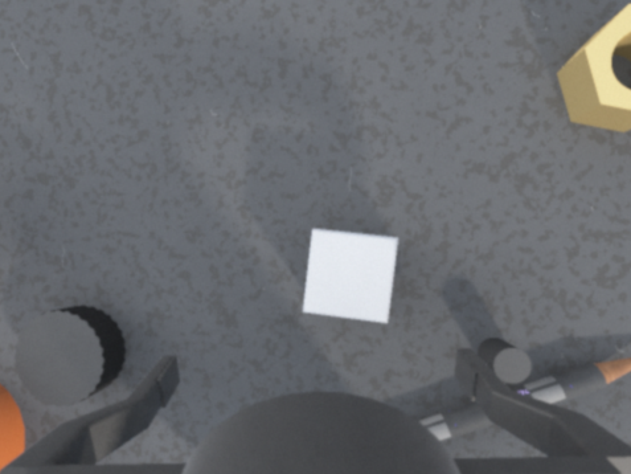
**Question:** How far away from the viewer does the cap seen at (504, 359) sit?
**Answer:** The camera is separated from the cap seen at (504, 359) by 15.4cm.

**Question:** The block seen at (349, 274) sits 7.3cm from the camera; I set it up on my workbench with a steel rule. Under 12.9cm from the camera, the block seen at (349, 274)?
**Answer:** Yes

